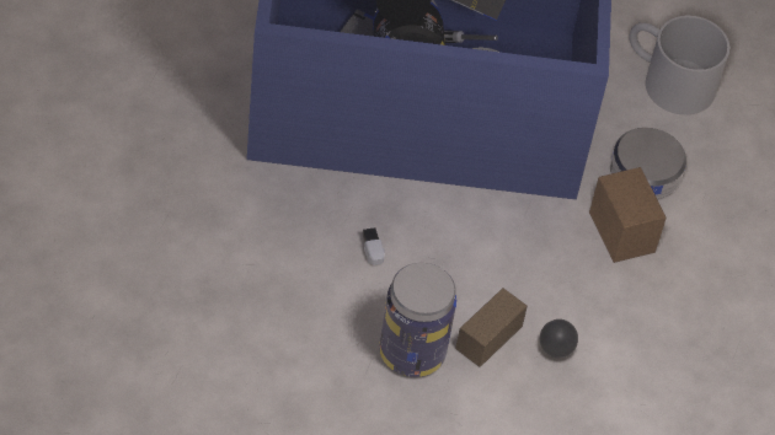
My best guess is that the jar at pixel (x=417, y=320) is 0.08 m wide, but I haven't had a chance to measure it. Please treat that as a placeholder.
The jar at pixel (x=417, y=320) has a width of 0.07 m.
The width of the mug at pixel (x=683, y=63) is 0.1 m.
